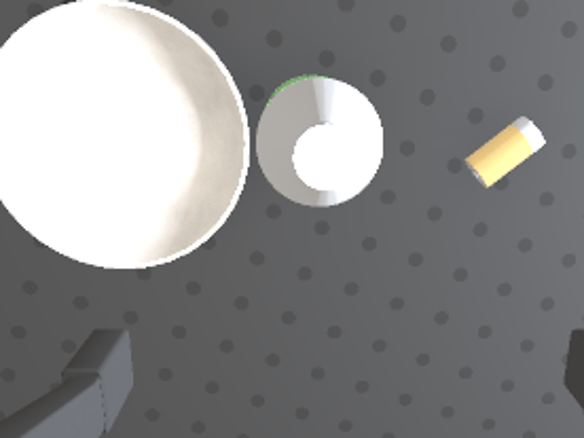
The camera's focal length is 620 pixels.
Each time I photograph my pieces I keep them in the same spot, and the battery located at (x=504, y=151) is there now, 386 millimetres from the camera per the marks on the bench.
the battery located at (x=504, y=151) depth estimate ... 386 millimetres.
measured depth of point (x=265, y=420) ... 454 millimetres.
